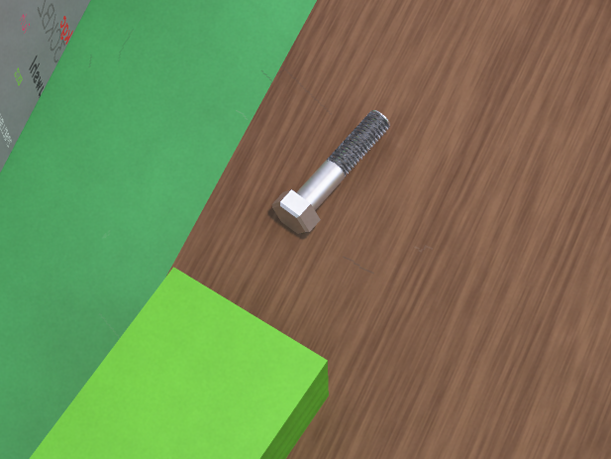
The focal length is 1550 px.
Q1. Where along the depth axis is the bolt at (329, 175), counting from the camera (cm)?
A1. 34.2

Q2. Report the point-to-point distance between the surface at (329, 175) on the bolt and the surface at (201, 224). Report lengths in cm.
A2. 3.1

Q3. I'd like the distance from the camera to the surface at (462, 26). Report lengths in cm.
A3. 36.7

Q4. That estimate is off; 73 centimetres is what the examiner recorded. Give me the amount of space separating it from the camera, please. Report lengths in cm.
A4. 73

